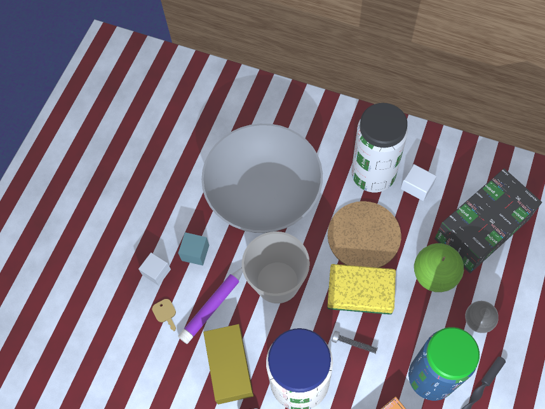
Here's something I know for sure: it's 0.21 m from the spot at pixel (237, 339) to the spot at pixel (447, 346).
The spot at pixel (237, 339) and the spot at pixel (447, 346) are 0.21 m apart.
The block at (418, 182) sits 0.773 m from the camera.
